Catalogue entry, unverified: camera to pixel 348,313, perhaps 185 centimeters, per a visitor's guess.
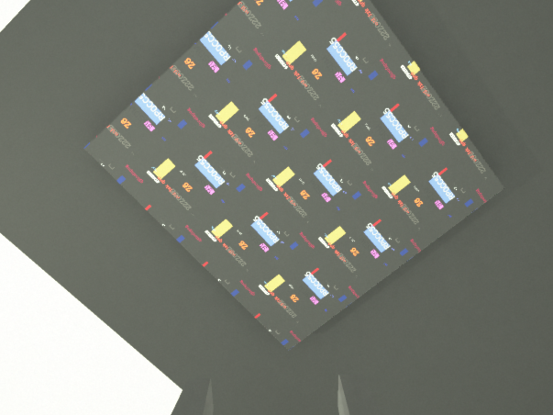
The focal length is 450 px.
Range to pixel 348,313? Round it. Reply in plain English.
It's about 42 centimeters away.
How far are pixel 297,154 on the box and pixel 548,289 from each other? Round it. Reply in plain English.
About 27 centimeters, straight-line.
